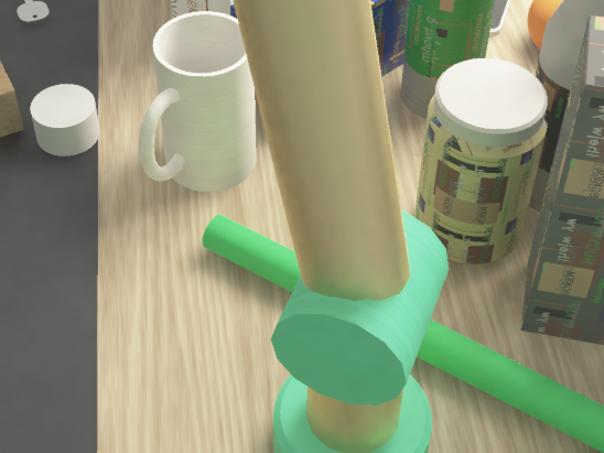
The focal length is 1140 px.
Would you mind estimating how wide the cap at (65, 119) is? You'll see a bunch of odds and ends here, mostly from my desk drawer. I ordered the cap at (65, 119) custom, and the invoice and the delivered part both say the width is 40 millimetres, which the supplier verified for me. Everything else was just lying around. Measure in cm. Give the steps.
True size ≈ 4.0 cm, as given
So the width is 4.0 cm.
